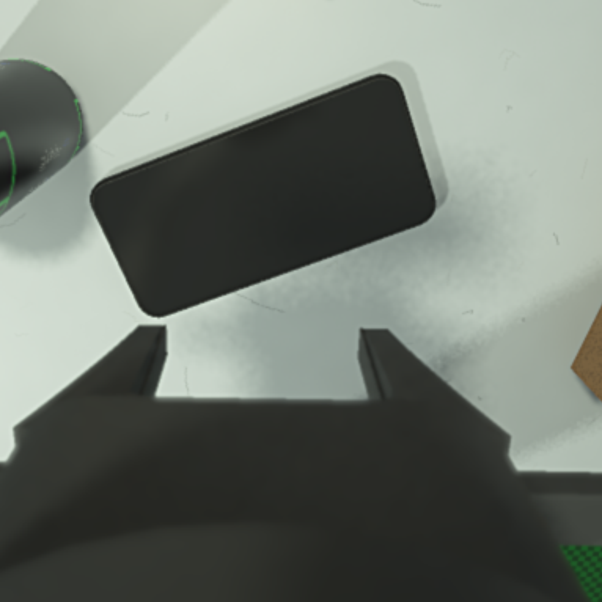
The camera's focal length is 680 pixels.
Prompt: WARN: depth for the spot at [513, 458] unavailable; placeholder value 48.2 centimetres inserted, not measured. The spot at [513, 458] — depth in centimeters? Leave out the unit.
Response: 38.8

